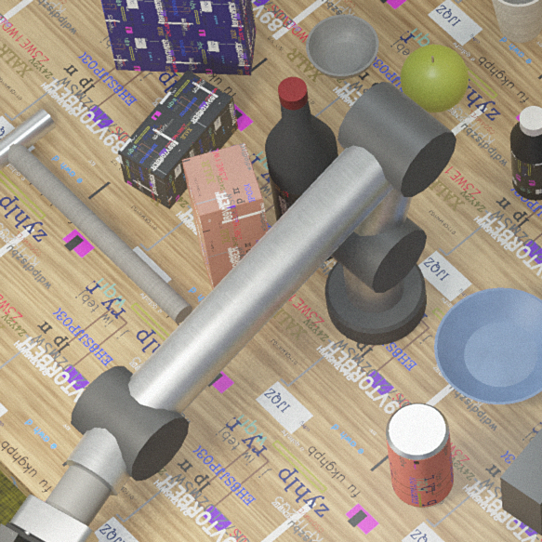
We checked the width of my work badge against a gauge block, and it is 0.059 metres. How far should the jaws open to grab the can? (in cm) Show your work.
Distance from the camera ≈ 397.1 cm
Edges: (388, 458), (450, 452)
Apparent size = √((450 − 388)² + (458 − 452)²) = 62 px
Focal length ≈ 3840 px
Actual size = distance from the camera × apparent size ÷ focal length = 397.1 × 62 ÷ 3840 = 6.4 cm
